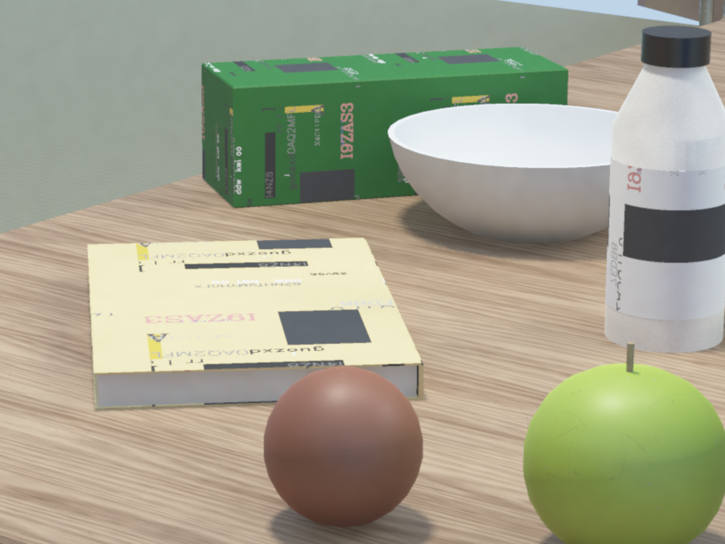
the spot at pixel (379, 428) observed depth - 84cm.
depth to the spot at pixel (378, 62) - 135cm.
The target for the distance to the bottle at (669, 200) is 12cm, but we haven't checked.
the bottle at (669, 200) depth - 105cm.
